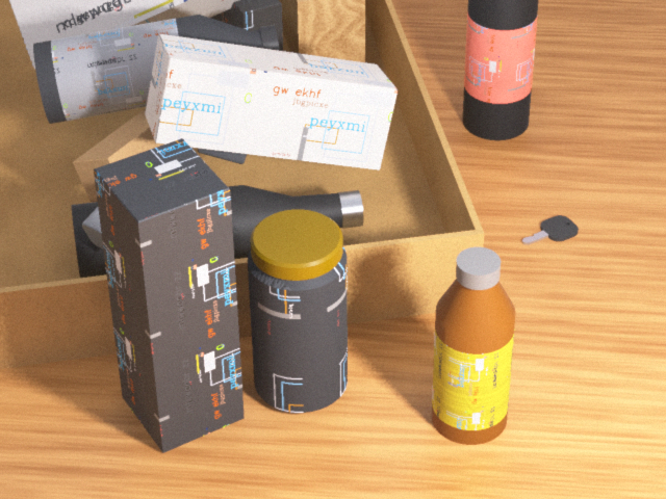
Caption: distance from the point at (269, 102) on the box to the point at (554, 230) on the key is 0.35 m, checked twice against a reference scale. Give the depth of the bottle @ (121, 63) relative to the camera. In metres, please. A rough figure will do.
1.83
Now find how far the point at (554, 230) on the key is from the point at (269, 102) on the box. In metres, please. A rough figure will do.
0.35
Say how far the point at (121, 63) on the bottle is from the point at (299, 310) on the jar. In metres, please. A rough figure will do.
0.45
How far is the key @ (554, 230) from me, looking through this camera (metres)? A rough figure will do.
1.84
